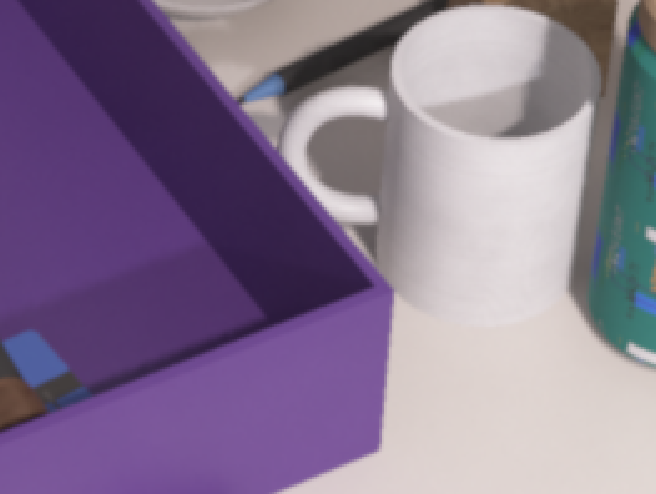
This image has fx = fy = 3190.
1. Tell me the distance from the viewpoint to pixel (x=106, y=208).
About 1.127 m from the camera.
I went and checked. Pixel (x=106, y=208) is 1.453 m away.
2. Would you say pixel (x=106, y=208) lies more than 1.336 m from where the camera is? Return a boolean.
true
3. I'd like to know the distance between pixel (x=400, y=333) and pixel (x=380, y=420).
It comes to 0.074 m.
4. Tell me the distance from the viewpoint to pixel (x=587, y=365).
1.403 m from the camera.
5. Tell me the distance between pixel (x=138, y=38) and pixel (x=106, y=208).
0.081 m
